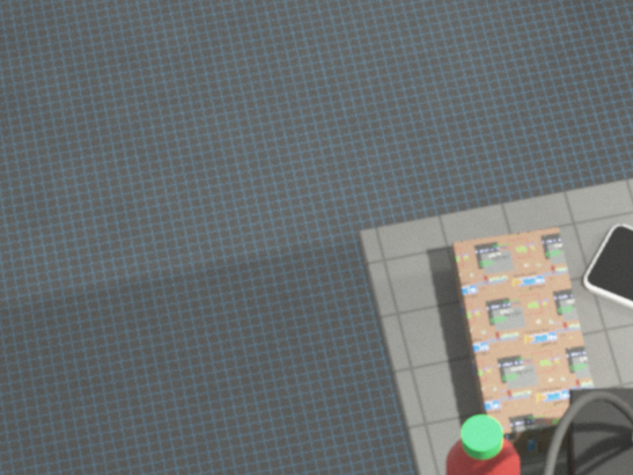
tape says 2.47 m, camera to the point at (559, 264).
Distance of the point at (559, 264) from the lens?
The depth is 2.47 m.
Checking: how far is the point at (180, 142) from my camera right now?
The depth is 3.65 m.
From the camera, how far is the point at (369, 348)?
That's 3.48 m.
